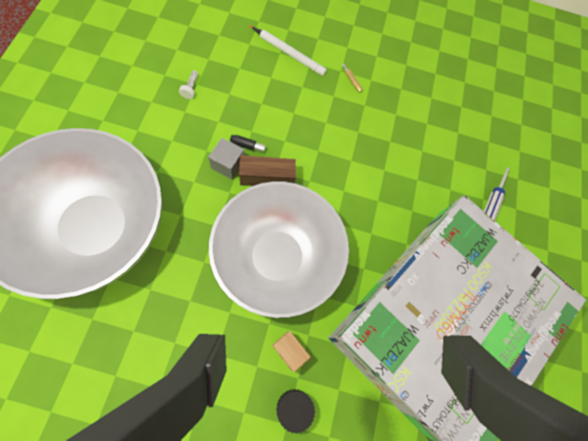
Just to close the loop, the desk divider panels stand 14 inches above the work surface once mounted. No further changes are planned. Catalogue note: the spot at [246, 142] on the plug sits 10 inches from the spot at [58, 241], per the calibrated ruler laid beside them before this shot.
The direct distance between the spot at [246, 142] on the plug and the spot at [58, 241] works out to 10 inches.
